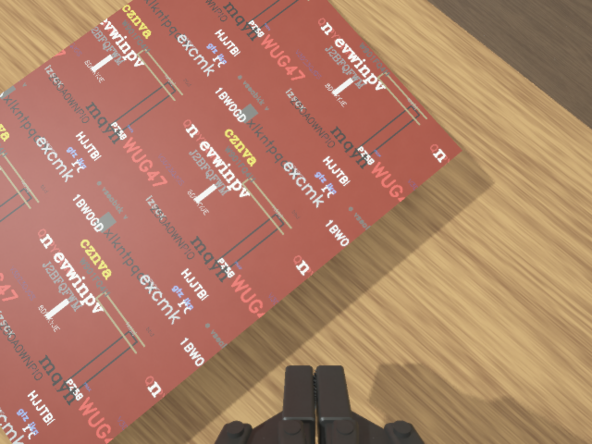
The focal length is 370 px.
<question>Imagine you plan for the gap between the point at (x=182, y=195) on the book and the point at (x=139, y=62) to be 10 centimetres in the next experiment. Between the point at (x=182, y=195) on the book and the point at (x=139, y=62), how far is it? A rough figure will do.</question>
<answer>Somewhere around 6 centimetres.</answer>
